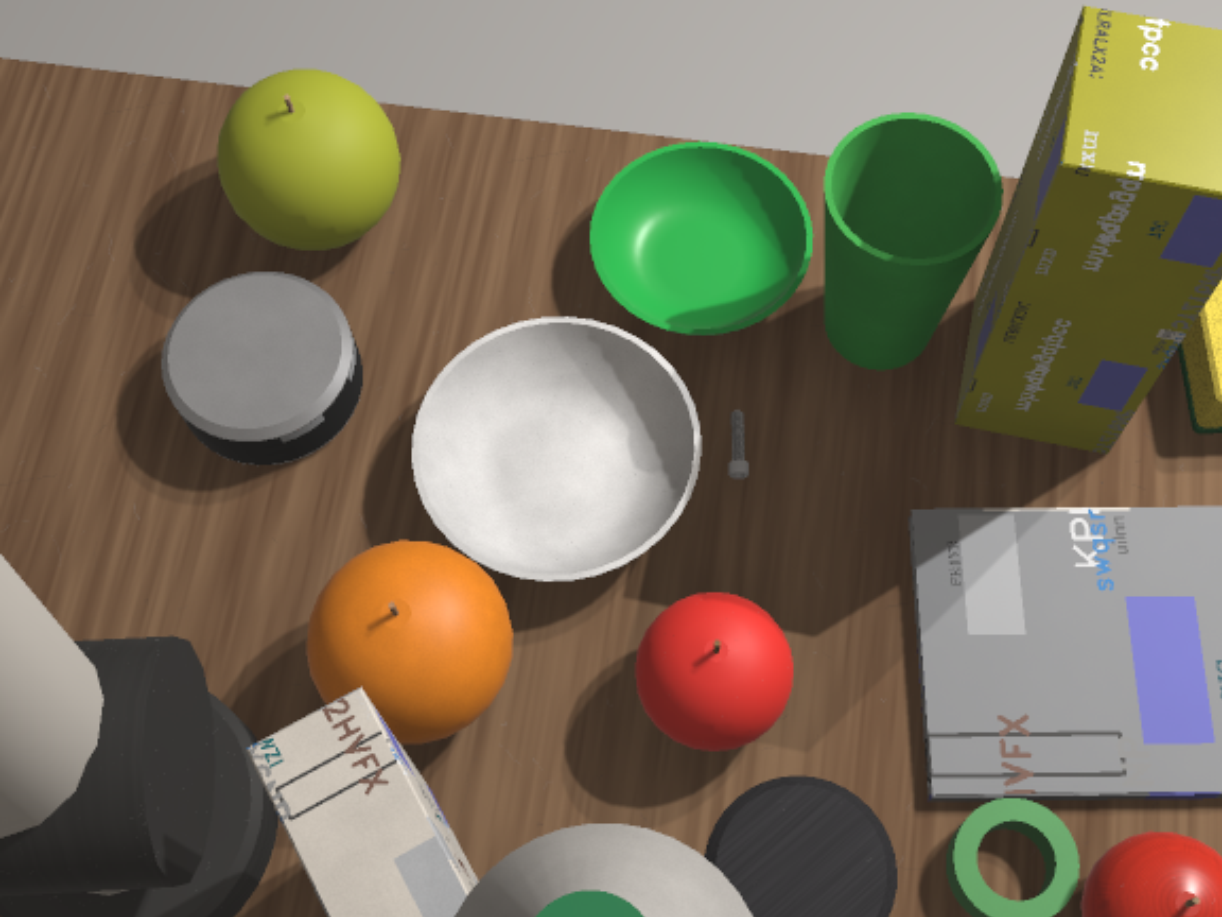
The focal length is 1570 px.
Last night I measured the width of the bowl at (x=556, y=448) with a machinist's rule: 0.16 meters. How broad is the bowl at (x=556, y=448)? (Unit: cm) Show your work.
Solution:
Physical size = 16.0 cm, as given
There's nothing to calculate: the width is 16.0 cm.
